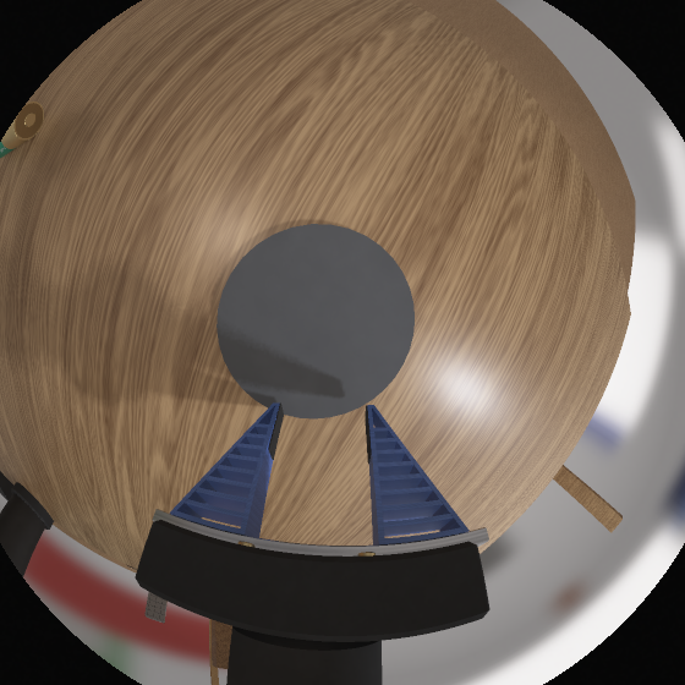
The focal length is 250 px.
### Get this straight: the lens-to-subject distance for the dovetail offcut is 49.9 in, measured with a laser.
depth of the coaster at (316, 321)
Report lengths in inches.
4.5 in.

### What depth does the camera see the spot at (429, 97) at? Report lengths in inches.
3.6 in.

